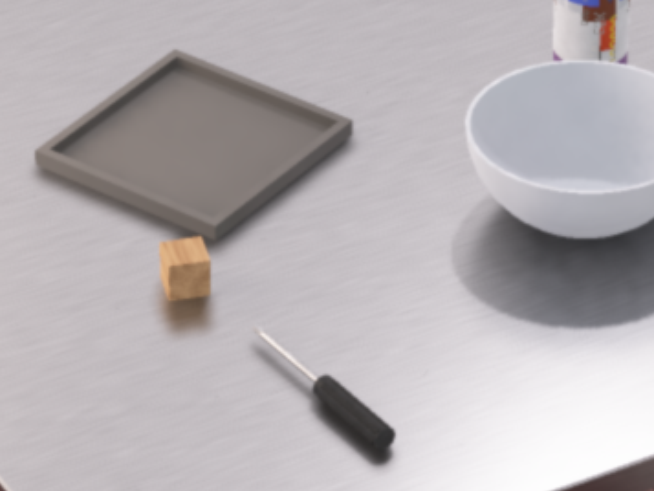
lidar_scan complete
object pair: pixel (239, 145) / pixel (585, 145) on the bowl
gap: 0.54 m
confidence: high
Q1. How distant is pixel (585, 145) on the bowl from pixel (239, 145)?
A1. 0.54 m

